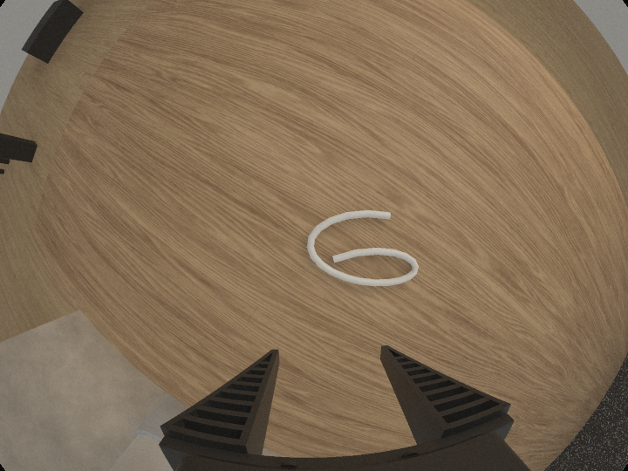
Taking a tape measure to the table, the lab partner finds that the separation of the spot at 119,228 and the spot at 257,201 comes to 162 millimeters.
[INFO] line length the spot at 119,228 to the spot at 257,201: 162 millimeters
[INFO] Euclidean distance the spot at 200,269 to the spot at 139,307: 96 millimeters
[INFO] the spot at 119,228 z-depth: 200 millimeters
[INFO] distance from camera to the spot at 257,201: 196 millimeters
